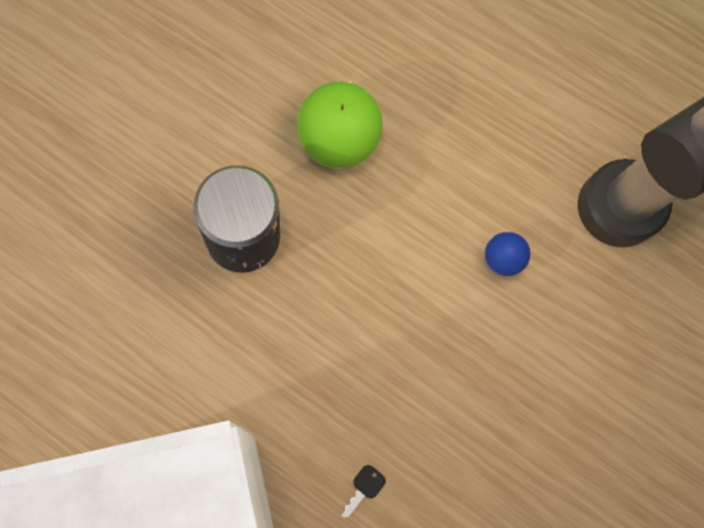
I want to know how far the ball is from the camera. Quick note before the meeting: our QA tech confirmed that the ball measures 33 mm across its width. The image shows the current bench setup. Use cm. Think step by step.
Real span ≈ 3.3 cm (as stated)
Opposite edges: (491, 269), (523, 238)
Span in the image = √((523 - 491)² + (269 - 238)²) = 45 px
Focal length ≈ 830 px
Distance from the camera = focal length · real span / span in the image = 830 · 3.3 / 45 = 60.9 cm
